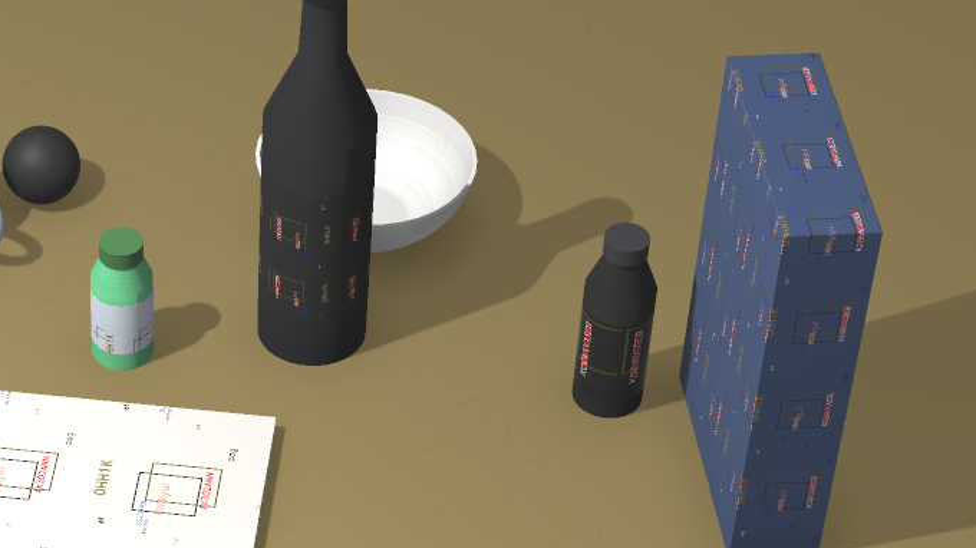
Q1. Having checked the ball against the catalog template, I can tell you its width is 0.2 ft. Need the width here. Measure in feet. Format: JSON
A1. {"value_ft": 0.2}

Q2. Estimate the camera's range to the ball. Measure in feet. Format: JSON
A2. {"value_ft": 8.5}

